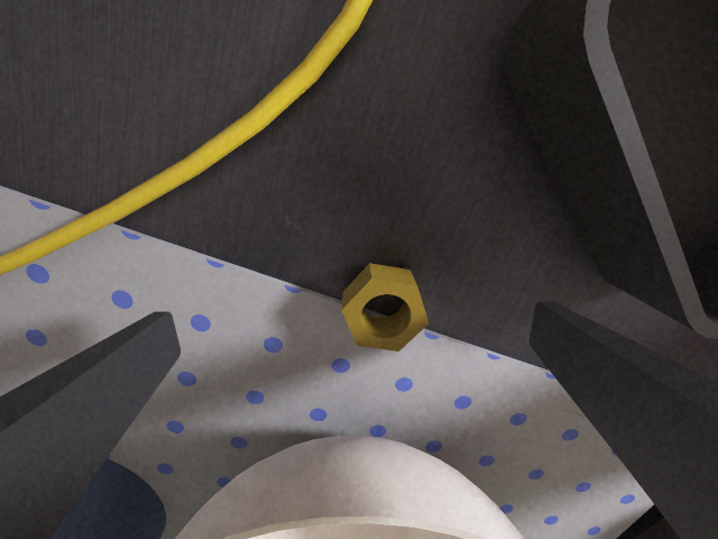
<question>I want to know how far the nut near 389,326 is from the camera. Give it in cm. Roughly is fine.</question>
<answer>12 centimetres</answer>
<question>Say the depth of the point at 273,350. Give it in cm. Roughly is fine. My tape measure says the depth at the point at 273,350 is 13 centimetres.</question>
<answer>13 centimetres</answer>
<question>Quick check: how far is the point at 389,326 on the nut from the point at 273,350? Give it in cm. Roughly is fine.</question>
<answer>5 centimetres</answer>
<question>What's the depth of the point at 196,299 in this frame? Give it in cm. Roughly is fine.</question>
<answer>12 centimetres</answer>
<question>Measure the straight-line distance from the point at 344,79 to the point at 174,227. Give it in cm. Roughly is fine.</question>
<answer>8 centimetres</answer>
